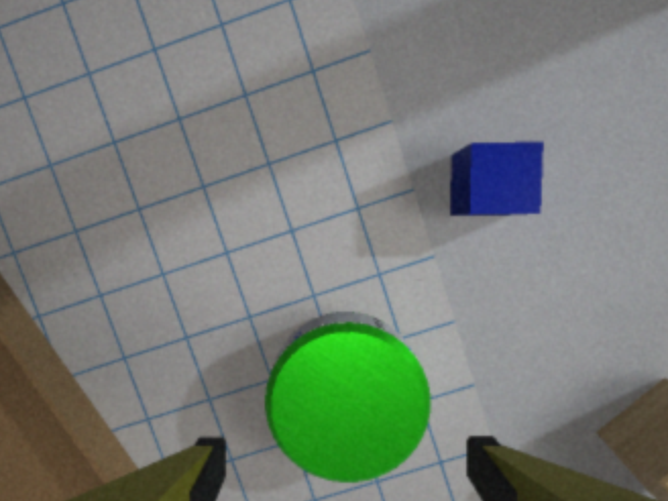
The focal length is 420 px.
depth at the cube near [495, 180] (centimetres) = 20
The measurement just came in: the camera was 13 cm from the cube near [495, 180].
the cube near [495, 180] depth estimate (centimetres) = 13
